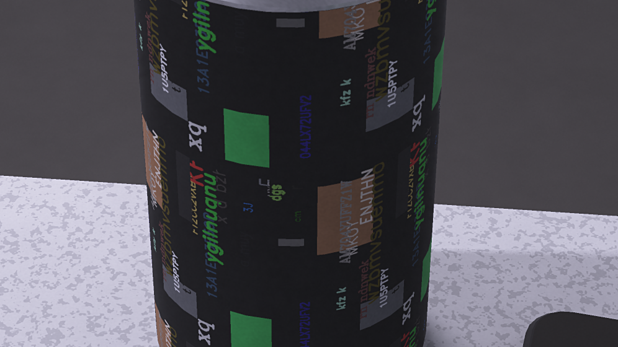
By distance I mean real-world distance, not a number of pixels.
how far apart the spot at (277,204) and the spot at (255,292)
Straight line: 2.6 centimeters.
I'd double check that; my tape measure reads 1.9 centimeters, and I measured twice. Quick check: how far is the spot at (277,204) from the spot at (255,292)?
1.9 centimeters
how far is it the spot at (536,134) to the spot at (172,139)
I get 85.5 centimeters.
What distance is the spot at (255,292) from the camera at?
27.9 centimeters.
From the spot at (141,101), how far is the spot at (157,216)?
It comes to 2 centimeters.
